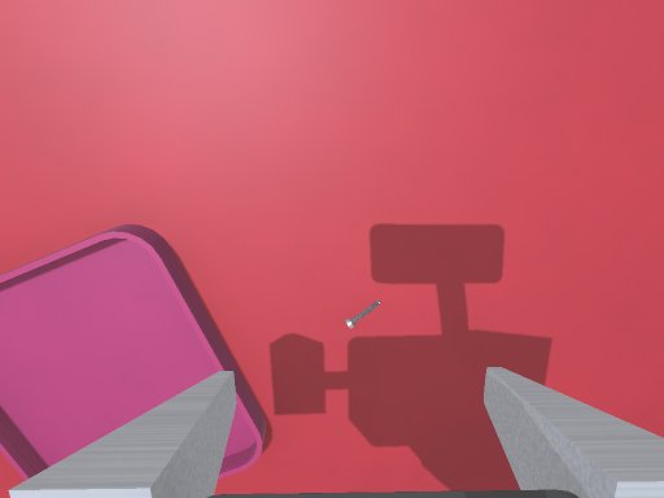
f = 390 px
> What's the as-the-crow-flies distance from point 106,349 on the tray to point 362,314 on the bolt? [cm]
14.7
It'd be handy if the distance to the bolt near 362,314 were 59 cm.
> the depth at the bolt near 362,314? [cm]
22.4
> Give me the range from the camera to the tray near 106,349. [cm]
22.5
